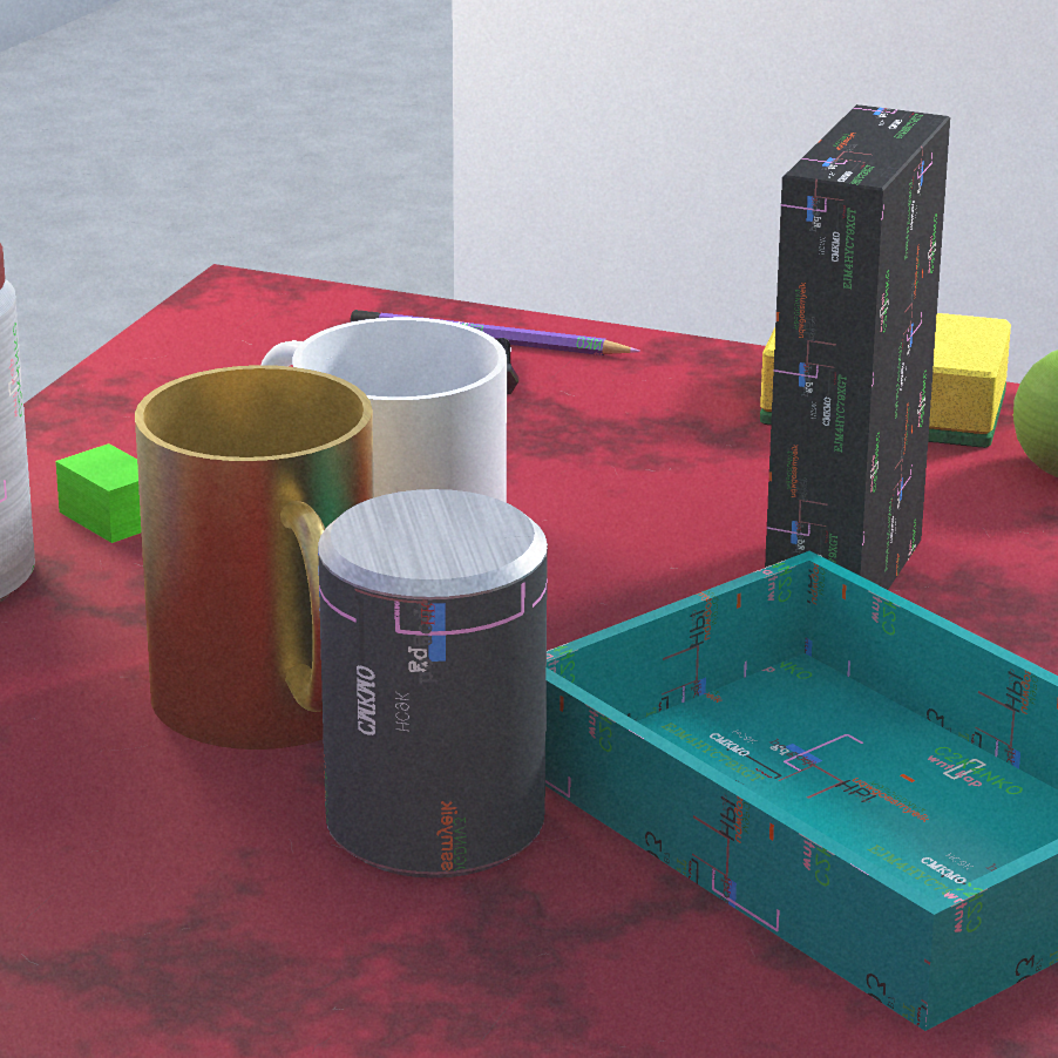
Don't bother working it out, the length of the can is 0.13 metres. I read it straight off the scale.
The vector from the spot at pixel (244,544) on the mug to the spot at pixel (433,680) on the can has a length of 0.112 metres.
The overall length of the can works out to 0.13 metres.
